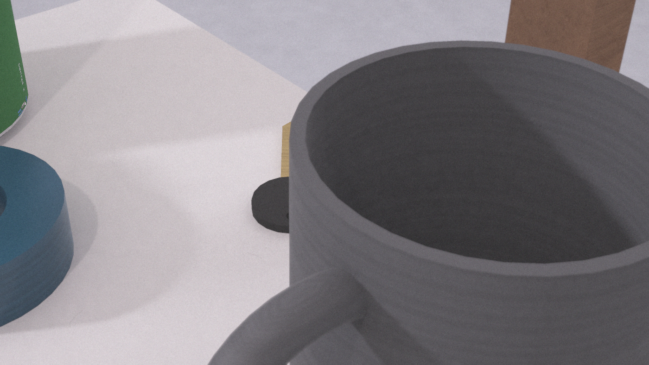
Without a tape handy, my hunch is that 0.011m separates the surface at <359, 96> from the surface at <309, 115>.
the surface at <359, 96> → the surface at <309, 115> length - 0.023m.
